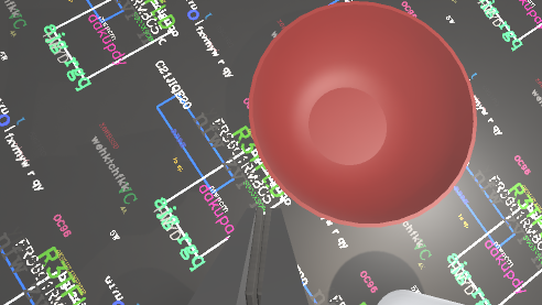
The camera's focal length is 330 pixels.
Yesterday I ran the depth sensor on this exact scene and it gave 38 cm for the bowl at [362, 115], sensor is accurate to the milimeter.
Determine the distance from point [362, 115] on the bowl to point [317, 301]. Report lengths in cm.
I get 21 cm.

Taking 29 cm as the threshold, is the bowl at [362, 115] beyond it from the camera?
Yes.

